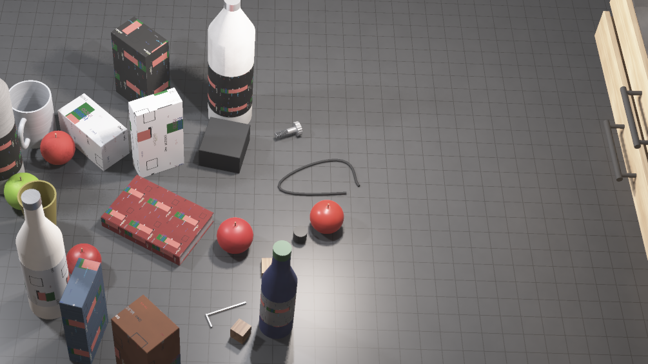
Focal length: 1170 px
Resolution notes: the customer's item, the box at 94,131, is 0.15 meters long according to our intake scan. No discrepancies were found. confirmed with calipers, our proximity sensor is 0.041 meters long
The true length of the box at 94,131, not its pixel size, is 0.15 meters.
